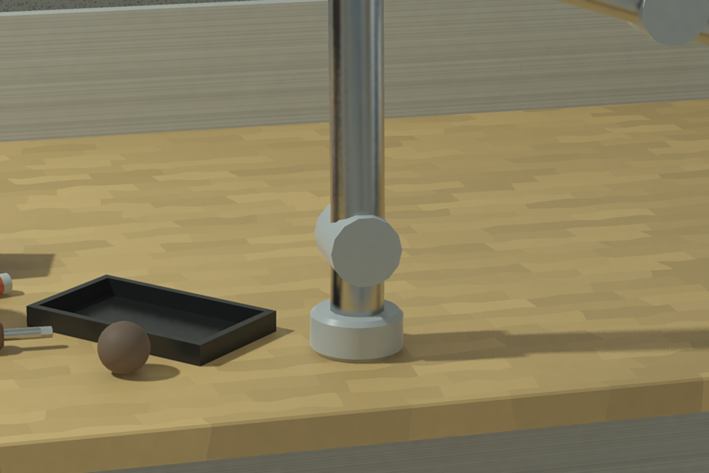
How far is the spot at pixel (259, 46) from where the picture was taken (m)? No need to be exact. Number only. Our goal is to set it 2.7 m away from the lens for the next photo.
2.8

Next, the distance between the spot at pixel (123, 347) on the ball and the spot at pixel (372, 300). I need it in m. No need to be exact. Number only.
0.2

